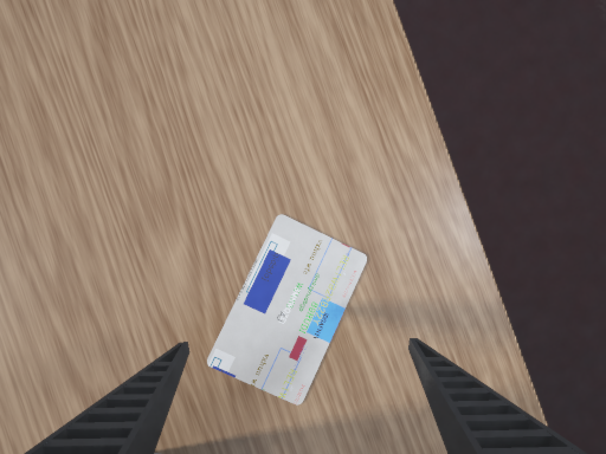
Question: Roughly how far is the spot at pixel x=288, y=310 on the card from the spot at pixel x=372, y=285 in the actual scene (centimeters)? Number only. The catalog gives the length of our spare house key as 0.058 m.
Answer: 4.7

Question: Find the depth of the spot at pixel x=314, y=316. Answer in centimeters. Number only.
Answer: 17.4

